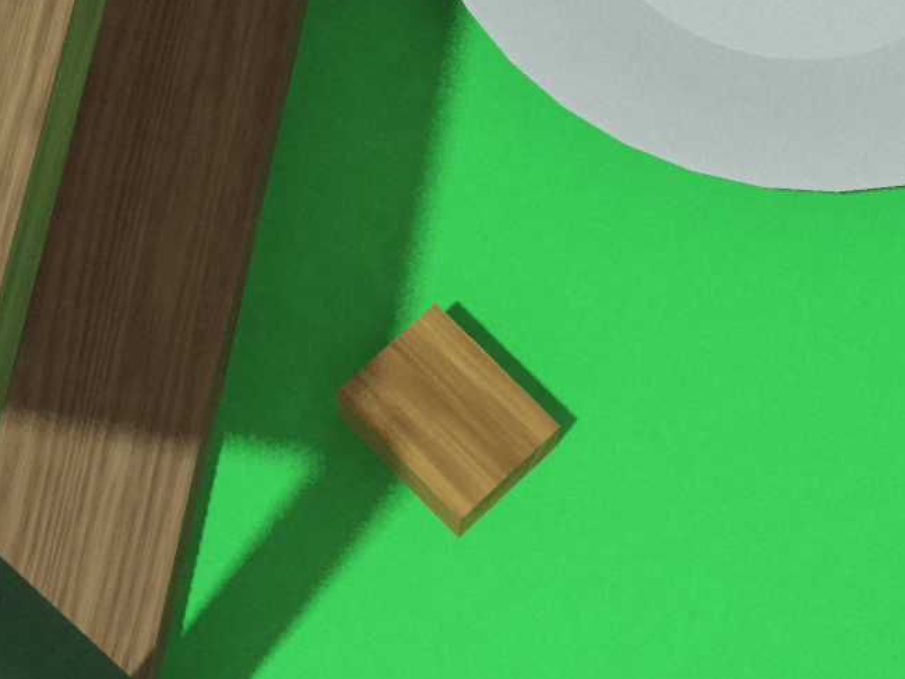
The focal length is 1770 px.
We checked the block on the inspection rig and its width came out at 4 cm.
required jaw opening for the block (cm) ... 4
